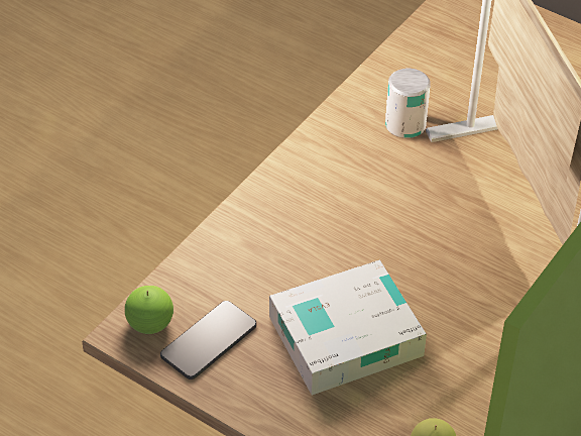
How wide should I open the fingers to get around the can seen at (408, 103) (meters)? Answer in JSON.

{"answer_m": 0.07}

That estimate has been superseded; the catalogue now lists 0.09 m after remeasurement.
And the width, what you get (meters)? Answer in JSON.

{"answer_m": 0.09}

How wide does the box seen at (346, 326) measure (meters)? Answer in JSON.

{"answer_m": 0.26}

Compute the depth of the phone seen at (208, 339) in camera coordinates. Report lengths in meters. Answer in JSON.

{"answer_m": 3.08}

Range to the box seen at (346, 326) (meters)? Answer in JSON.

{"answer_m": 3.03}

